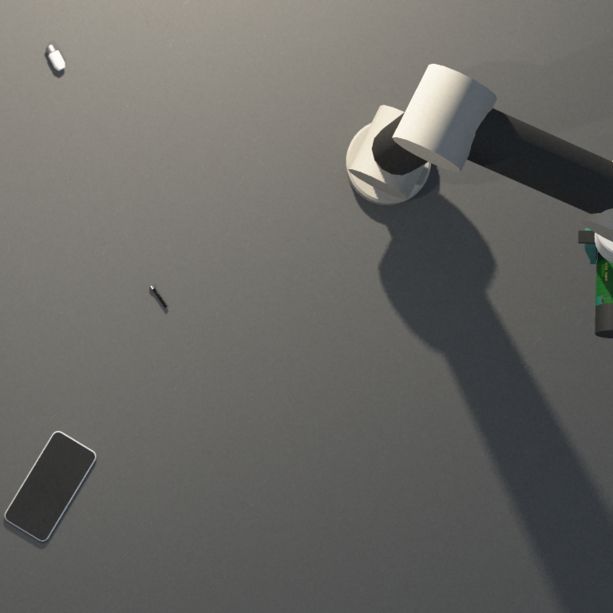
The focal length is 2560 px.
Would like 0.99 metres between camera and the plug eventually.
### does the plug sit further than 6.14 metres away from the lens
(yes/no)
No.

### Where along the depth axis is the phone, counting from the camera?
3.93 metres.

